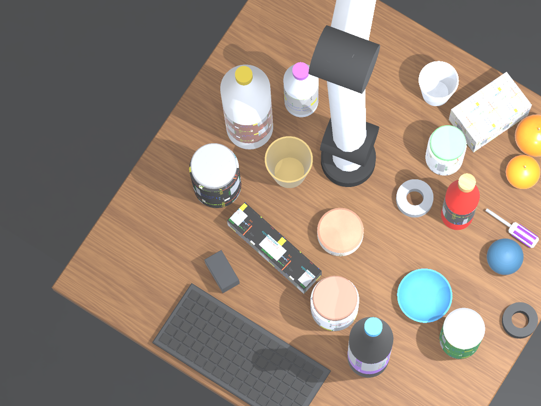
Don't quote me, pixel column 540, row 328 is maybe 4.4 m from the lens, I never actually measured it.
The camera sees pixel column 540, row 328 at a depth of 4.29 m.
